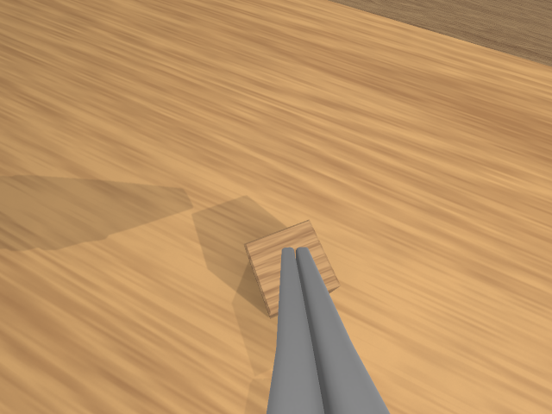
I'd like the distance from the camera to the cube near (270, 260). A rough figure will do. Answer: 17 centimeters
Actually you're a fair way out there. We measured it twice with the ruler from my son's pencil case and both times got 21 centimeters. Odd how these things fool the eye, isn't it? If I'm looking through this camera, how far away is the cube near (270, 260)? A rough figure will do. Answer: 21 centimeters
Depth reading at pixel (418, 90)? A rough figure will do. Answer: 36 centimeters
